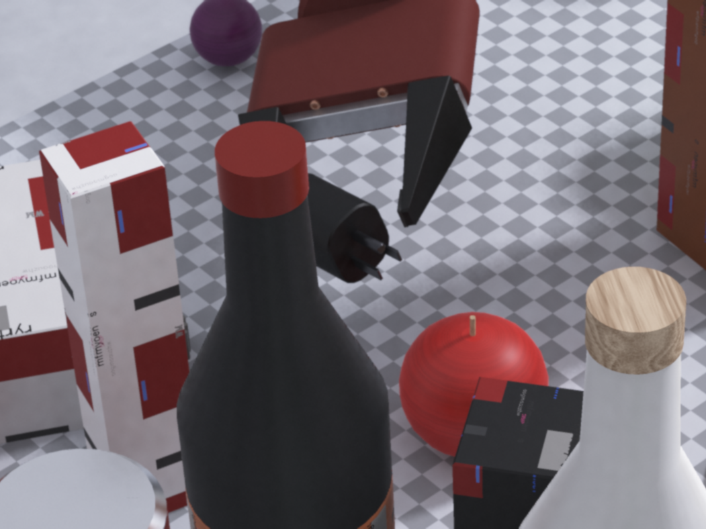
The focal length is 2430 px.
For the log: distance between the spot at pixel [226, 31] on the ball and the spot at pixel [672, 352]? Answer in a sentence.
The distance is about 631mm.
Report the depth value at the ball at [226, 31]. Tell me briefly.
Around 1318mm.
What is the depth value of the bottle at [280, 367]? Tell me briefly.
Estimated at 827mm.
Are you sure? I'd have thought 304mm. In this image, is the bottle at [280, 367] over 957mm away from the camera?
nope
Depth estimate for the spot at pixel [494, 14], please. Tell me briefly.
1373mm, roughly.
